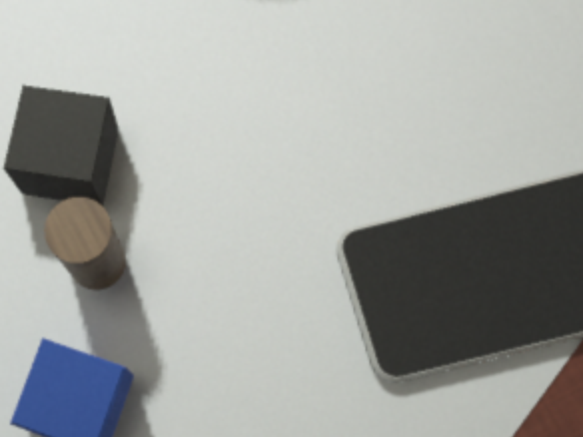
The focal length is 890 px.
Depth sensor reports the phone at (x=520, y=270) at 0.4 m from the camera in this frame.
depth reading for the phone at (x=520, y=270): 0.4 m
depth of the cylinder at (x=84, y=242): 0.337 m
